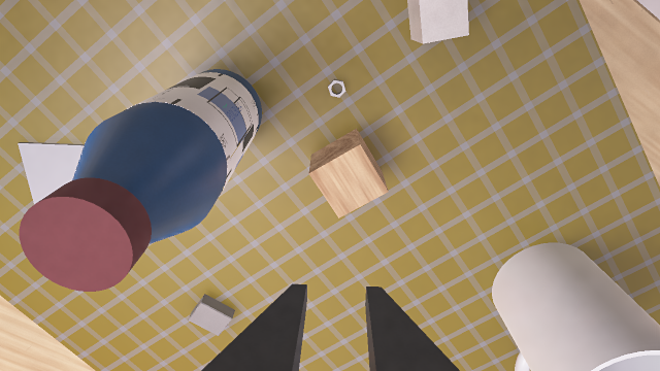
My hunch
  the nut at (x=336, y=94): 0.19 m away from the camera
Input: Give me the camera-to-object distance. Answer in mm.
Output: 253
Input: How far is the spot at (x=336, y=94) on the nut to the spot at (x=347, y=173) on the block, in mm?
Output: 51
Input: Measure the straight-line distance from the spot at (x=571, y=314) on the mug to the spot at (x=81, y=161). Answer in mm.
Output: 259
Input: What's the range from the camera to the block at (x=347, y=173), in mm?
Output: 241
